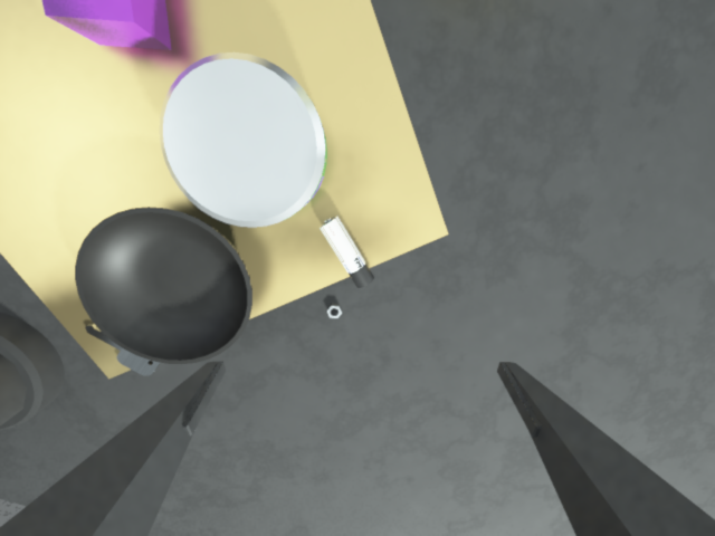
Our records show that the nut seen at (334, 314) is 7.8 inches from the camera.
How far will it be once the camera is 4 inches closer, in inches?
3.8
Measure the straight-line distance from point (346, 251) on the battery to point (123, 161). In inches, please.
5.3
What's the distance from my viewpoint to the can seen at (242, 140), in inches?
5.3
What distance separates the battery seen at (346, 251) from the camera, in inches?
6.8
